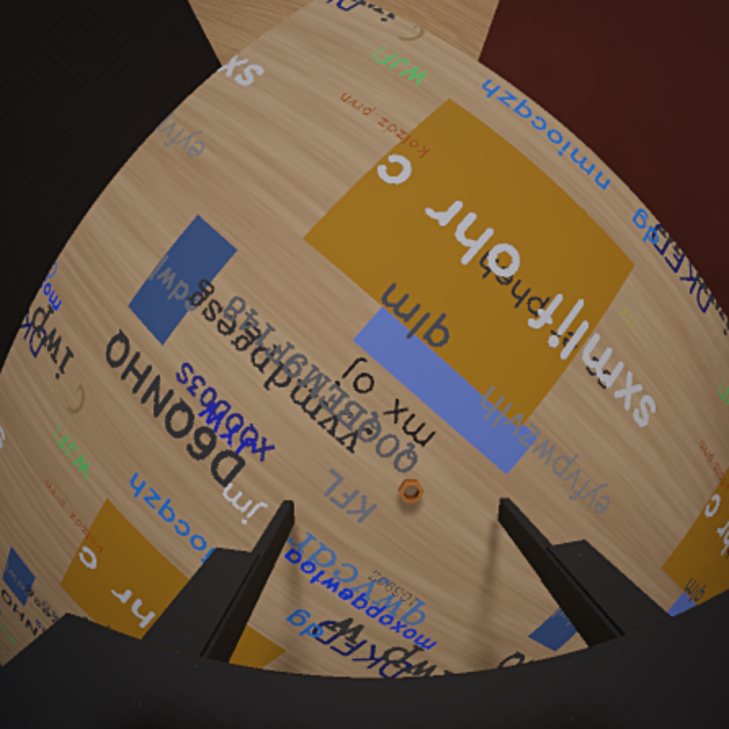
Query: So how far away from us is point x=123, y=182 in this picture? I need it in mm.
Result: 163
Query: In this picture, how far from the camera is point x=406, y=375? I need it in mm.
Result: 161
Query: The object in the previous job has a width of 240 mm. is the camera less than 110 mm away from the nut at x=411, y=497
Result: nope
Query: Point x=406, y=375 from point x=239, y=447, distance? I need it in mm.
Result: 83
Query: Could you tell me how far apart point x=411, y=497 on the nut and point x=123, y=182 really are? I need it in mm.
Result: 224
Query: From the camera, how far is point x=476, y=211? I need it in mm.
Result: 159
